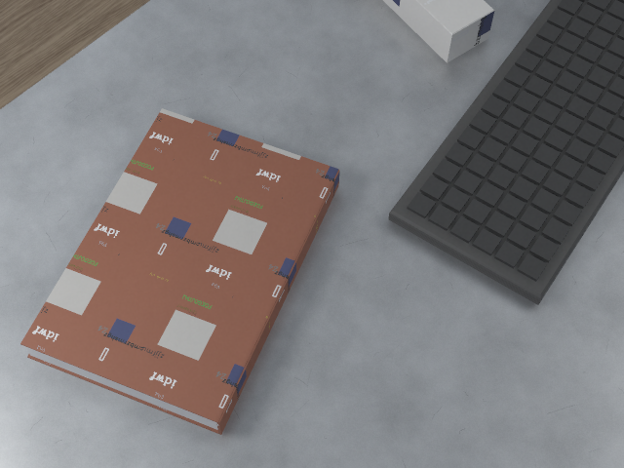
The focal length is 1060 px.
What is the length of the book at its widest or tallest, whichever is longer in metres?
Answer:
About 0.221m, I think.
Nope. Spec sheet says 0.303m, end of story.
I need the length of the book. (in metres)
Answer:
That's given as 0.303m.
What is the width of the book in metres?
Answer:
0.212m wide.
